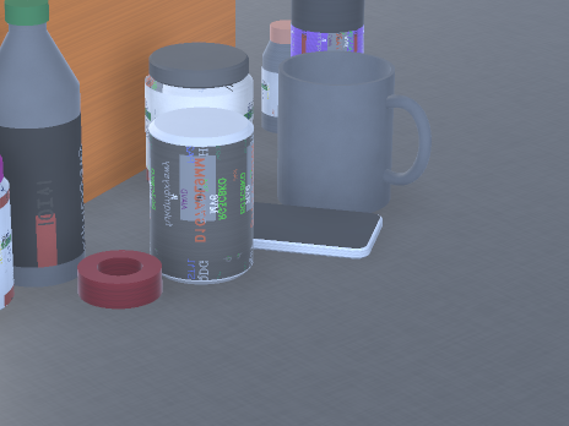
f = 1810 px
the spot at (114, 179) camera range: 145 centimeters
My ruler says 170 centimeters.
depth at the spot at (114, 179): 170 centimeters
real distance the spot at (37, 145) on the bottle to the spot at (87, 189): 22 centimeters
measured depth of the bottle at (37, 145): 144 centimeters
